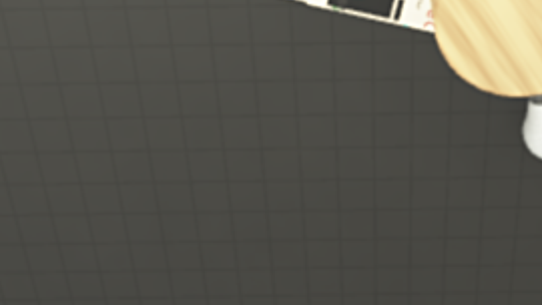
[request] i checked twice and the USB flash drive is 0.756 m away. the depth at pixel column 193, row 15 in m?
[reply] 0.304 m
